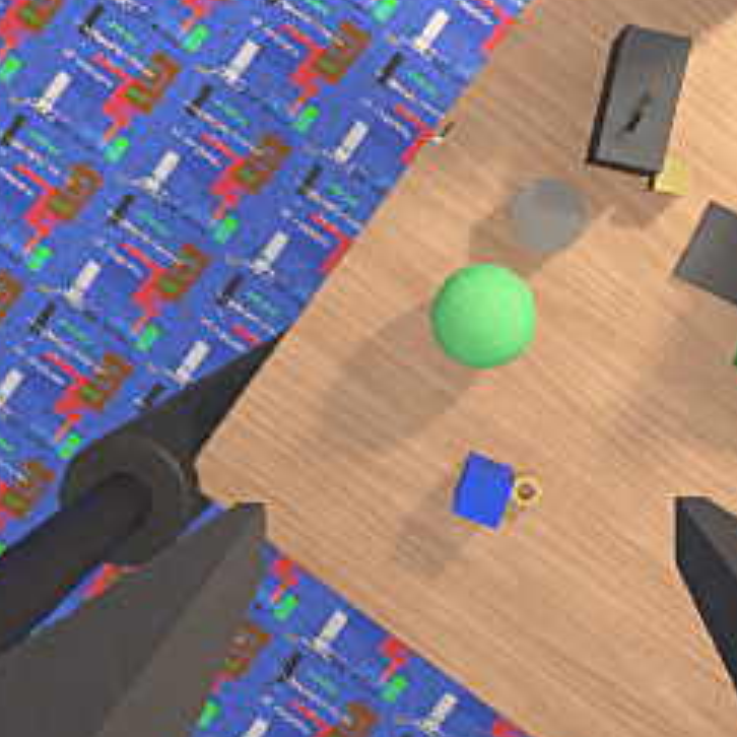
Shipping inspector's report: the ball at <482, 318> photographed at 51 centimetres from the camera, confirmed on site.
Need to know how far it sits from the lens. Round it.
The depth is 51 centimetres.
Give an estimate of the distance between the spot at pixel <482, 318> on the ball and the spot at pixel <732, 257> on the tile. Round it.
It comes to 22 centimetres.
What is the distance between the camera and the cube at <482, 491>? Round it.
58 centimetres.
